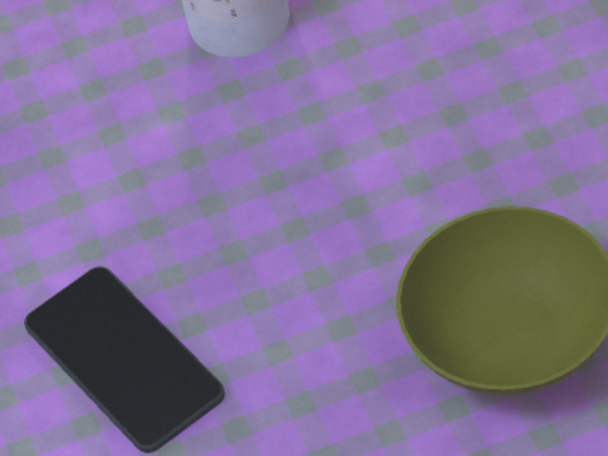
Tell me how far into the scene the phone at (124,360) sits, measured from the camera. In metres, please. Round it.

1.8

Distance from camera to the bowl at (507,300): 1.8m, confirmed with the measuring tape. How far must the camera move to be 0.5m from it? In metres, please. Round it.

1.3

